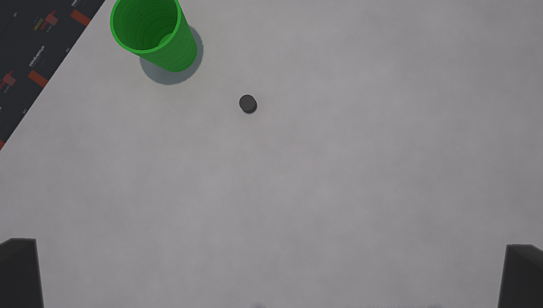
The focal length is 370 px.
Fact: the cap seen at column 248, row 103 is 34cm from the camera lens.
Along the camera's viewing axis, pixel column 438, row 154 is 32.5cm out.
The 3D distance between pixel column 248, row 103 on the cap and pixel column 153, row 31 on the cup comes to 11.6cm.
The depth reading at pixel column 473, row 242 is 31.2cm.
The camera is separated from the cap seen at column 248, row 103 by 34cm.
